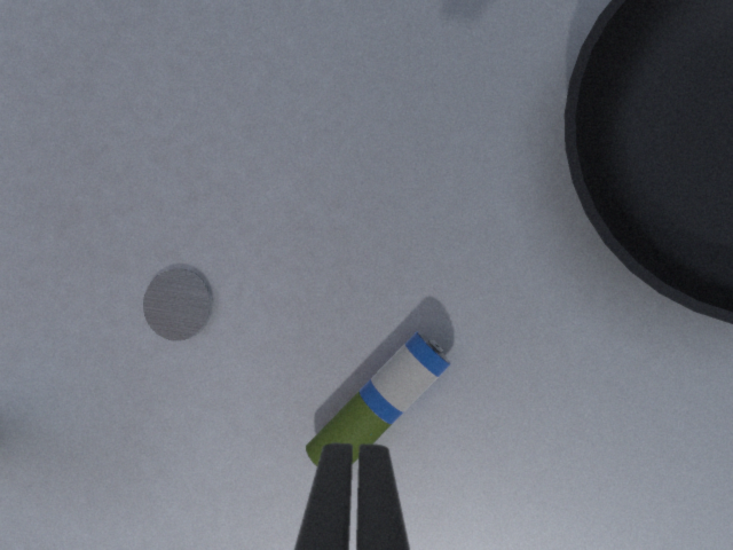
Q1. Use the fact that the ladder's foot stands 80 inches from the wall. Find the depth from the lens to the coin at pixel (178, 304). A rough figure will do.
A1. Estimated at 9 inches.

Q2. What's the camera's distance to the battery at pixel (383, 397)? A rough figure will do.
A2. It's about 8 inches away.

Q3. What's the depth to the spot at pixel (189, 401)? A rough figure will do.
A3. It's roughly 9 inches from the lens.

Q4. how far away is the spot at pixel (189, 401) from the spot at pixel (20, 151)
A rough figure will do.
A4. About 4 inches.

